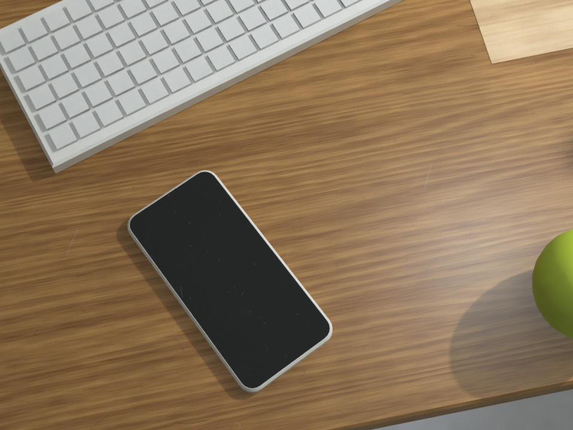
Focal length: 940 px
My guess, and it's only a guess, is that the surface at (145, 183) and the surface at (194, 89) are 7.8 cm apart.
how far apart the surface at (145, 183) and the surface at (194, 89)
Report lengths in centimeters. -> approx. 8 cm
